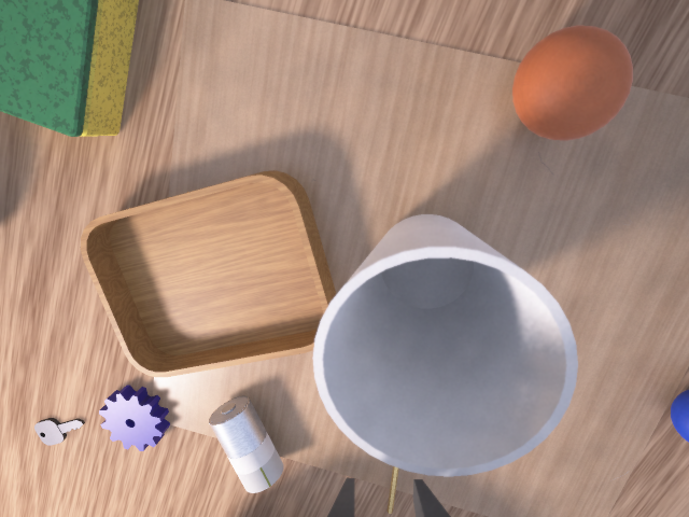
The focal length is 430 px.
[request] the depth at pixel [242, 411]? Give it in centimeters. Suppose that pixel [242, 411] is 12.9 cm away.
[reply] The depth is 12.9 centimetres.
